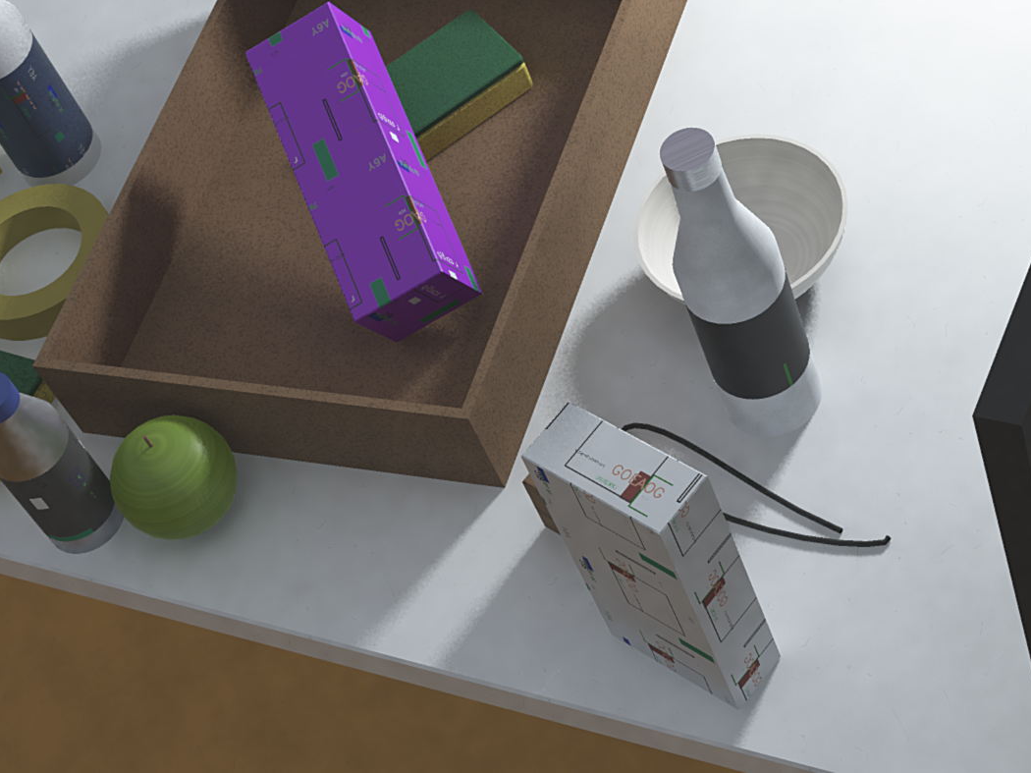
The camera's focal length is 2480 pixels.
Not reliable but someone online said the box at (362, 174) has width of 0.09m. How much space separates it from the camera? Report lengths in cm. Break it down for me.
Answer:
Real size ≈ 8.2 cm
Endpoints: (304, 197), (420, 147)
Apparent size = sqrt((420 - 304)^2 + (197 - 147)^2) = 126 px
Distance from the camera = focal length * real size / apparent size = 2480 * 8.2 / 126 = 161.4 cm
